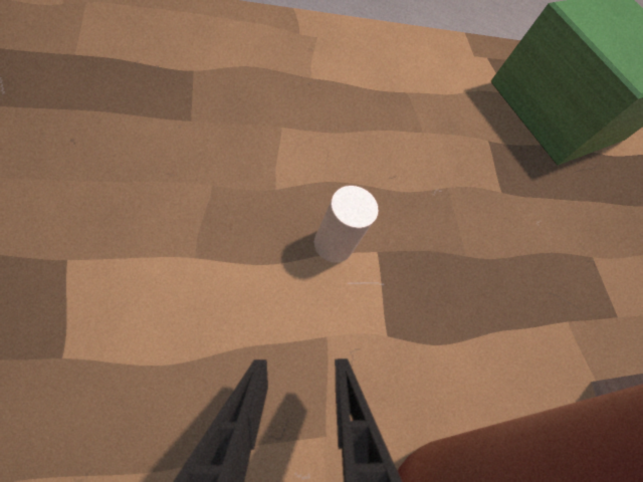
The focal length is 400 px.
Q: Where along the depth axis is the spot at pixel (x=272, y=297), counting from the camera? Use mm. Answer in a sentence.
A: Measured from the camera, the spot at pixel (x=272, y=297) is 141 millimeters away.
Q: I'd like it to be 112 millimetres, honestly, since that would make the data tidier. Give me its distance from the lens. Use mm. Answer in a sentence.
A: The z-distance from the camera to the spot at pixel (x=272, y=297) is 141 millimeters.
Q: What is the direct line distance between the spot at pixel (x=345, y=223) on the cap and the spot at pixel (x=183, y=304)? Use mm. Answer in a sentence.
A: A straight line from the spot at pixel (x=345, y=223) on the cap to the spot at pixel (x=183, y=304) would be 61 millimeters long.
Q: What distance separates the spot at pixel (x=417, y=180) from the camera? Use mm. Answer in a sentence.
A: The distance between the lens and the spot at pixel (x=417, y=180) is 180 millimeters.
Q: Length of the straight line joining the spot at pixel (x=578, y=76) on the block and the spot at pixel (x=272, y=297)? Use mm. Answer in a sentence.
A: Taking depth into account, the spot at pixel (x=578, y=76) on the block and the spot at pixel (x=272, y=297) are 168 millimeters apart.
